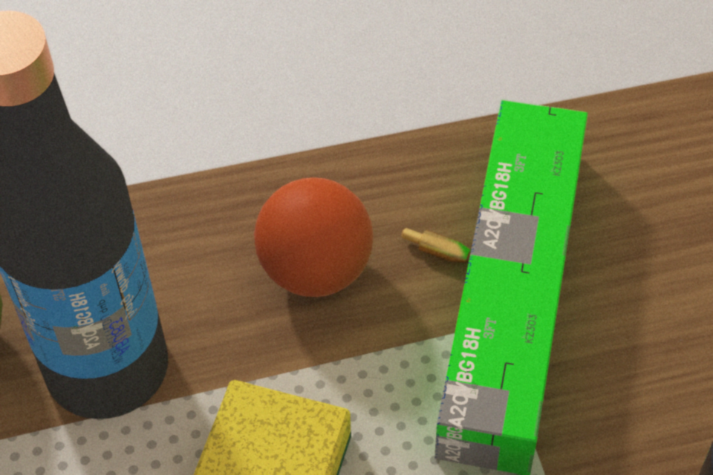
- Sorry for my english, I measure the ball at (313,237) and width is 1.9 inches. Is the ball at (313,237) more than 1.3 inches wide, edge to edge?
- Yep.
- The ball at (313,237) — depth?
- Approximately 23.1 inches.
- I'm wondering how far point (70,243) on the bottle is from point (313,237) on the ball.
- Approximately 4.8 inches.
